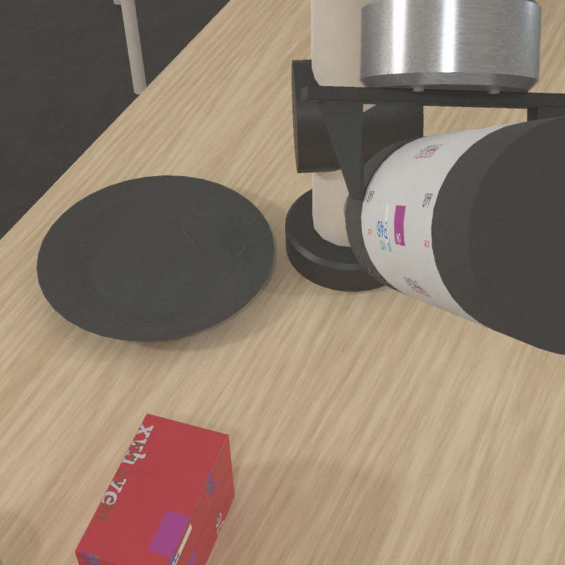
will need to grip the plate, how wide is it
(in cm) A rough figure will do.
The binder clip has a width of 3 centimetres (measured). 22
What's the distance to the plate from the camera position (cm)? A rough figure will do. 99
